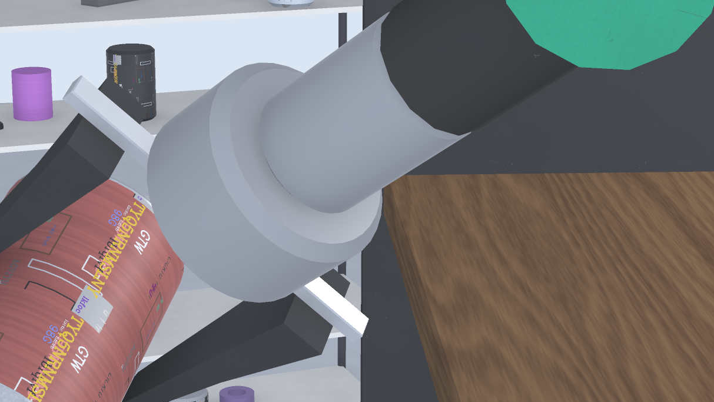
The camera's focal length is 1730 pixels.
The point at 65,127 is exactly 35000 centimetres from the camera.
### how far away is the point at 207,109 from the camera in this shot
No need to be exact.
52 centimetres

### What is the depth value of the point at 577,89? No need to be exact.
125 centimetres

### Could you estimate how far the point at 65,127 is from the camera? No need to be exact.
Roughly 261 centimetres. The 35000 centimetres figure must have the wrong number or unit.

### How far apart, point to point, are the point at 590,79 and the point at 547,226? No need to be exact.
21 centimetres

